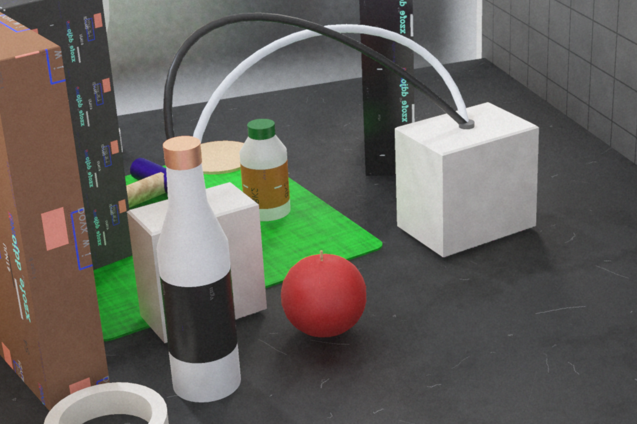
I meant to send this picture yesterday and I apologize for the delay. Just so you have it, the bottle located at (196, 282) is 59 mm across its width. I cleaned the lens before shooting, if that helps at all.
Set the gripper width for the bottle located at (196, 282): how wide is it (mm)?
59 mm.
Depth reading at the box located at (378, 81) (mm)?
1407 mm.
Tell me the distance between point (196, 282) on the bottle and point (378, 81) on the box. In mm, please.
483 mm.
